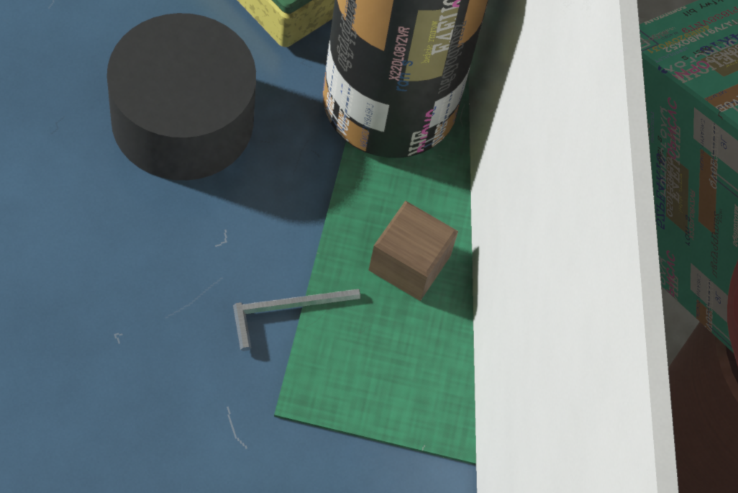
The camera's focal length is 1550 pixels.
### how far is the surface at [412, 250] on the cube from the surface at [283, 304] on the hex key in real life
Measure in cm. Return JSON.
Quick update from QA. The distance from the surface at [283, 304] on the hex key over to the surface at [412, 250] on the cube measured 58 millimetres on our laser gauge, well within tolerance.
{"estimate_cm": 5.8}

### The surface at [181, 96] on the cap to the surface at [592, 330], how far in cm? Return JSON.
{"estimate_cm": 27.3}

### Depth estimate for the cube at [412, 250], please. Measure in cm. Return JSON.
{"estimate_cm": 63.4}

